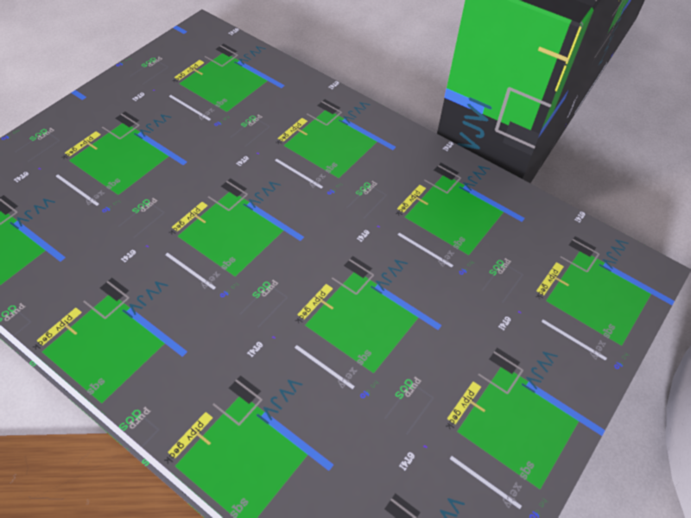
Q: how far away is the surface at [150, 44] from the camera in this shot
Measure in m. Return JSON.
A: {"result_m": 0.269}
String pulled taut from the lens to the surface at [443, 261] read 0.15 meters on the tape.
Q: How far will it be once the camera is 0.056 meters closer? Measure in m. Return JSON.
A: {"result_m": 0.094}
